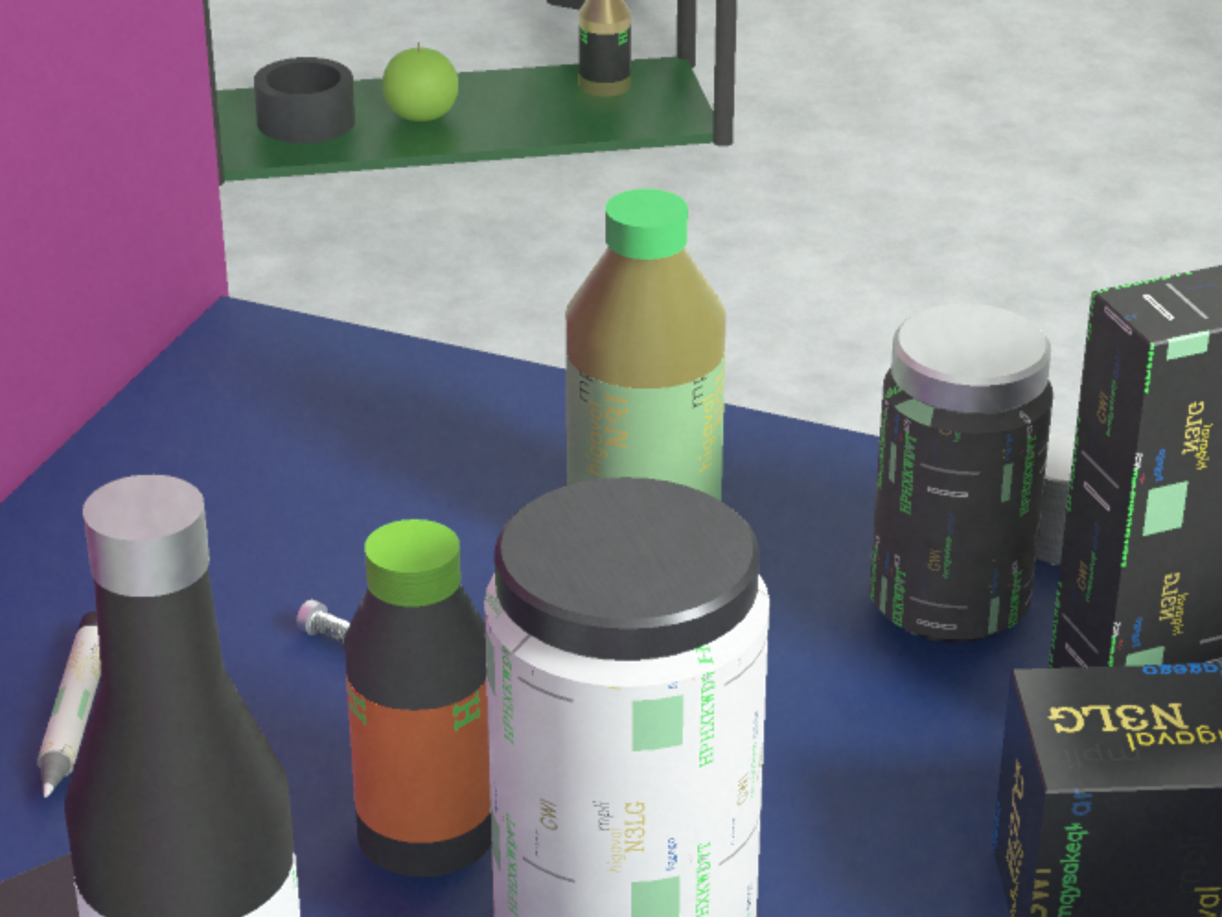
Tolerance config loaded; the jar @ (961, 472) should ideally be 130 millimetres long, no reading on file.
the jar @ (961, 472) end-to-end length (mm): 125
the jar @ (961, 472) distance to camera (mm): 1014
